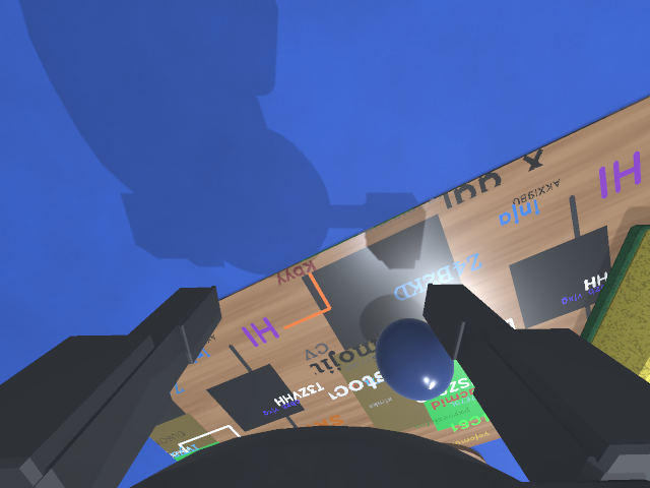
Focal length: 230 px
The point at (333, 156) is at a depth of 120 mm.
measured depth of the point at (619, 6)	100 mm
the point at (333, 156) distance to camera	120 mm
